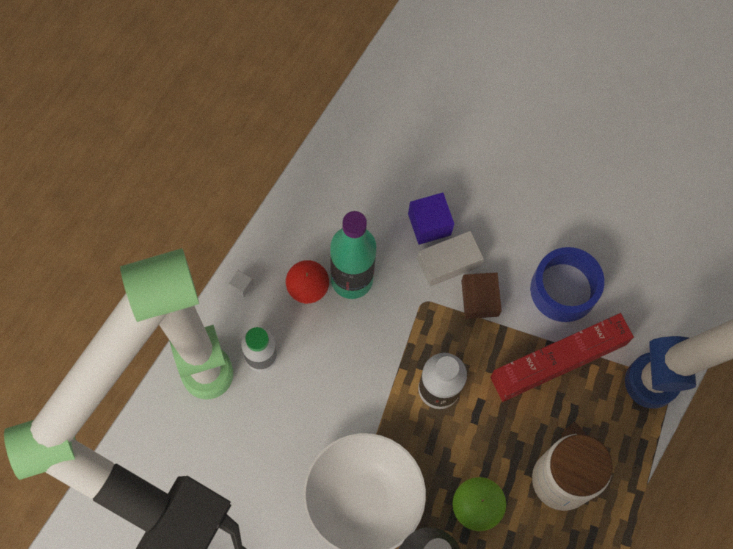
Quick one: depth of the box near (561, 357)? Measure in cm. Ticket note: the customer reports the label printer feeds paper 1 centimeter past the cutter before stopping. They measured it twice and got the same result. approx. 161.1 centimeters
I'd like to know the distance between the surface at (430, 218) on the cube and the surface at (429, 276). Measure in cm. approx. 8.1 centimeters
